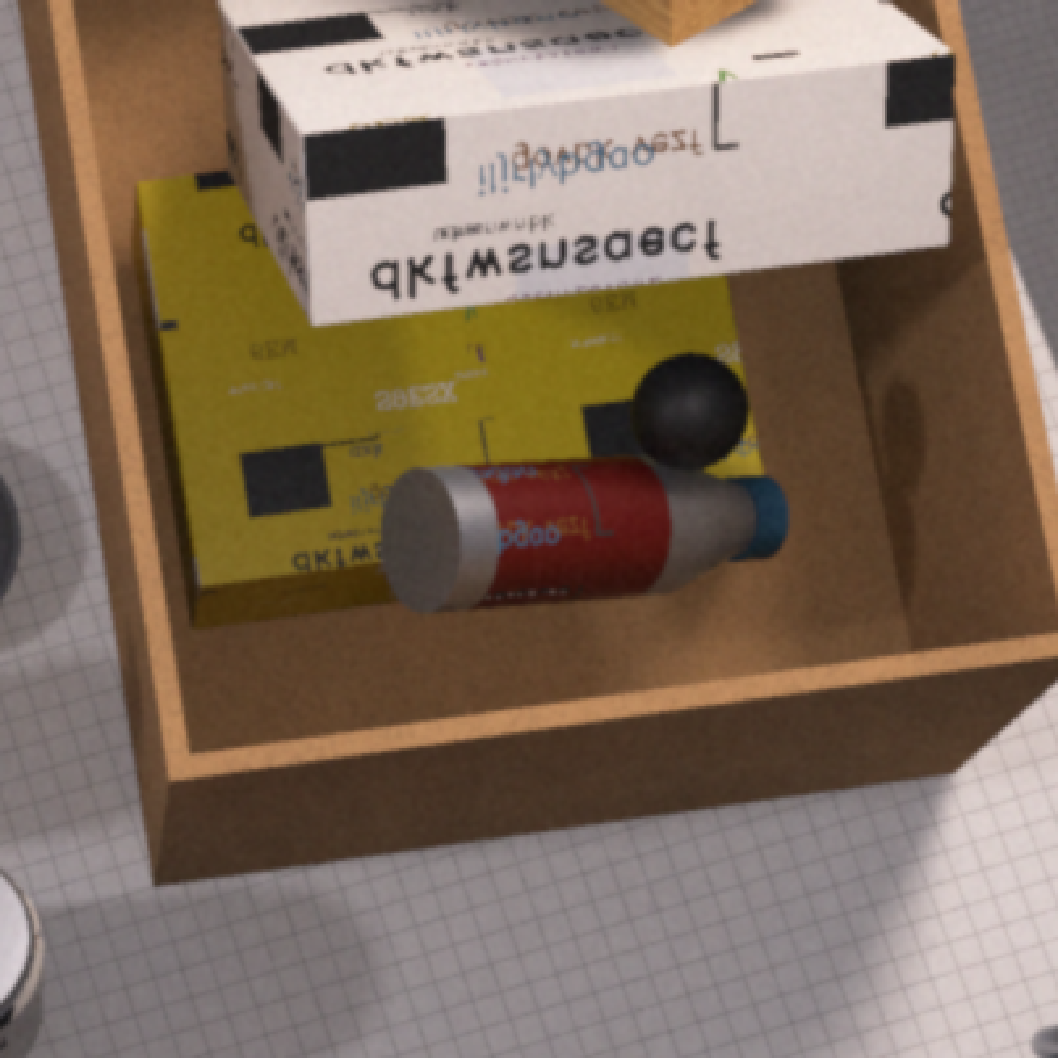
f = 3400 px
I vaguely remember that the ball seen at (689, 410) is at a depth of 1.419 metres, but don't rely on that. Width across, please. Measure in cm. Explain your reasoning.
Distance ≈ 113.9 cm
Edges: (639, 386), (740, 437)
Apparent span = sqrt((740 - 639)^2 + (437 - 386)^2) = 113 px
Physical span = distance * apparent span / focal length = 113.9 * 113 / 3400 = 3.8 cm
